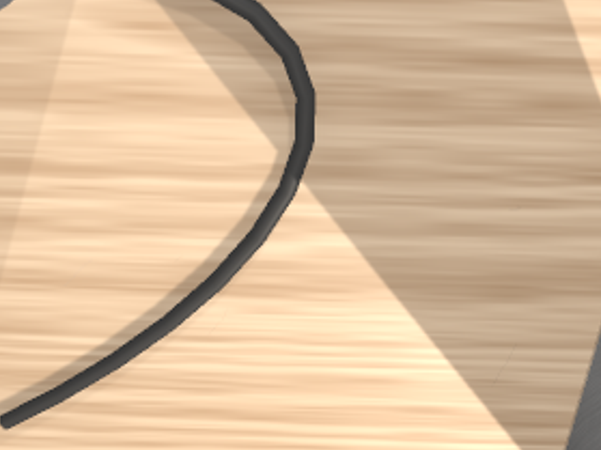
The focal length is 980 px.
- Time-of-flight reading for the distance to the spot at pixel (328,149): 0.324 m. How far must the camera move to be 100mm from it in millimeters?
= 224
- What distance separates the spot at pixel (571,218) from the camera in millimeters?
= 344
